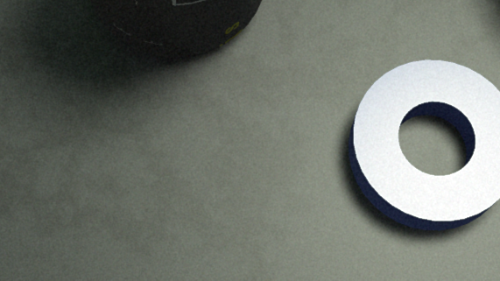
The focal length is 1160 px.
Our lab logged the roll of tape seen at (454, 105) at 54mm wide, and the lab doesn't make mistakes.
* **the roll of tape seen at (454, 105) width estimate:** 54mm.
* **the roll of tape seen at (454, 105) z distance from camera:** 383mm.
